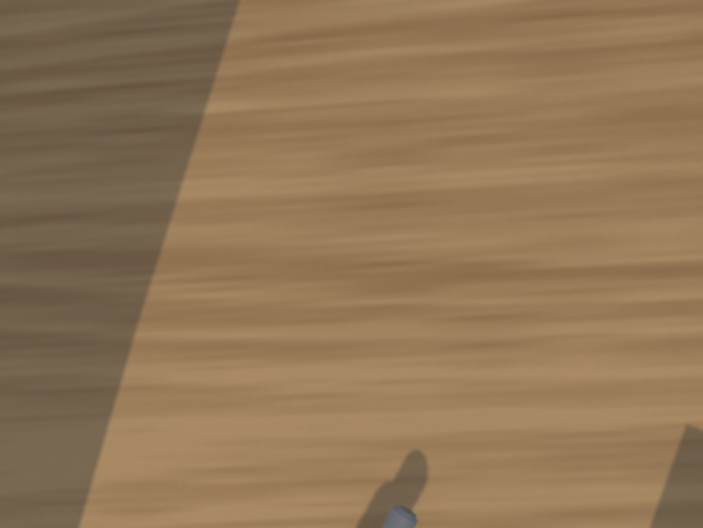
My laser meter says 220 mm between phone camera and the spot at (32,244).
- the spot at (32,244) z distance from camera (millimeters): 220
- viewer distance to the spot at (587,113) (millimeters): 208
